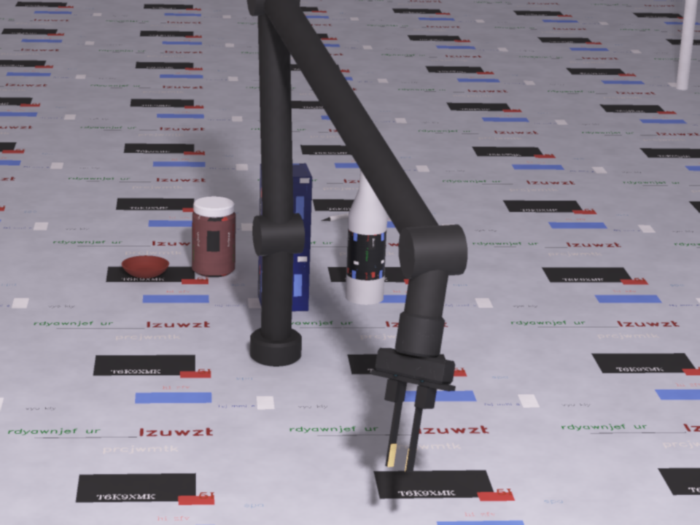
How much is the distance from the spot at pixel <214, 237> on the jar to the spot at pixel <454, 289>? about 0.4 m
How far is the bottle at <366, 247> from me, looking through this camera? about 2.5 m
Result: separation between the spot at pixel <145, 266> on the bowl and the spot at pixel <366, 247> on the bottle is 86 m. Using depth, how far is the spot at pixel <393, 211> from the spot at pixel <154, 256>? about 0.9 m
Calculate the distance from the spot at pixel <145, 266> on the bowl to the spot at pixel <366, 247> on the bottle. I think there's been a mix-up: it looks like 0.4 m, not 86 m.
